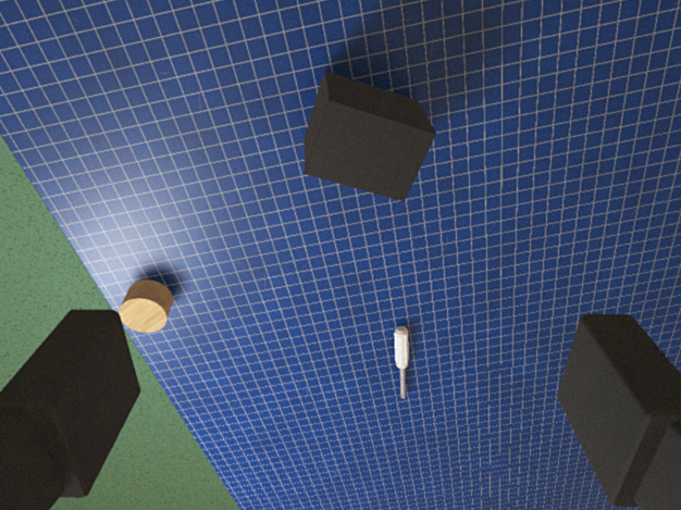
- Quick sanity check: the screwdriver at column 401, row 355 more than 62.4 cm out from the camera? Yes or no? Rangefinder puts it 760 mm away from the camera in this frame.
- yes
